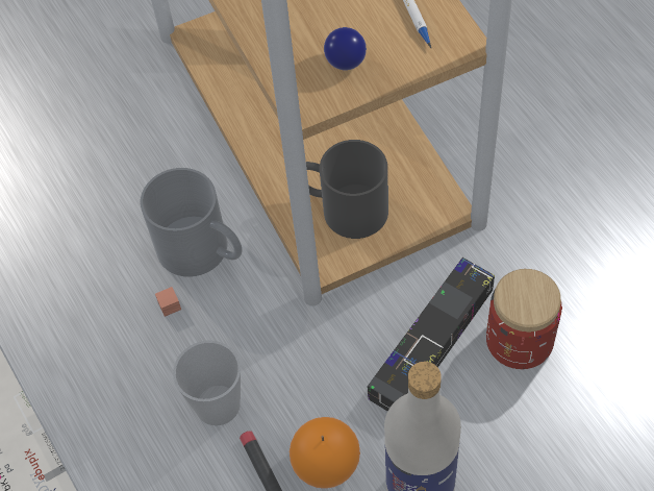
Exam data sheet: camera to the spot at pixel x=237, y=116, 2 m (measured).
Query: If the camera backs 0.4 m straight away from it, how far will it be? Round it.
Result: 2.4 m.
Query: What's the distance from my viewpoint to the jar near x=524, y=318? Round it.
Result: About 1.7 m.
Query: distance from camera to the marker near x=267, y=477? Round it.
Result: About 1.7 m.
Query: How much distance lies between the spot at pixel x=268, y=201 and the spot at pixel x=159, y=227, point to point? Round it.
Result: About 0.2 m.
